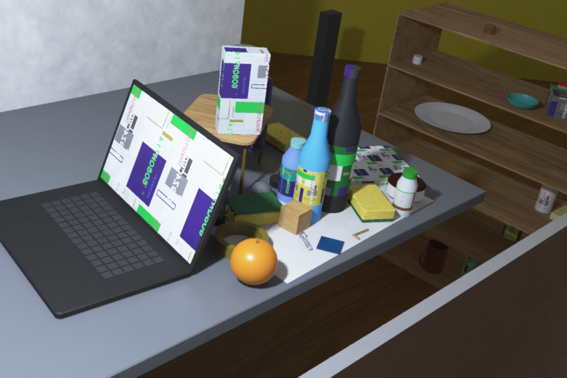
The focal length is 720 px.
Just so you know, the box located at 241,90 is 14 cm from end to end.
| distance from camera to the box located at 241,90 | 112 cm |
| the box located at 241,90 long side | 14 cm |
